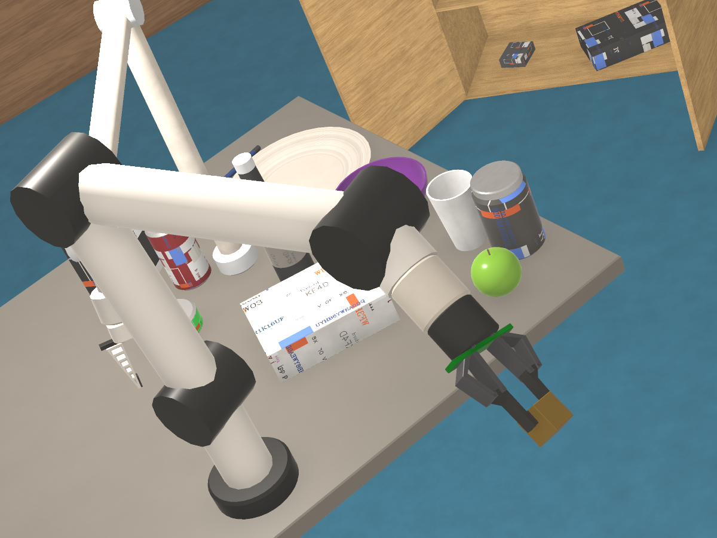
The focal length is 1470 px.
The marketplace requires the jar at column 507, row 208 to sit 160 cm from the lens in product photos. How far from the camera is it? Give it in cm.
Approximately 208 cm
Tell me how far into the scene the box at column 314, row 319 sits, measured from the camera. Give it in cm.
Approximately 212 cm
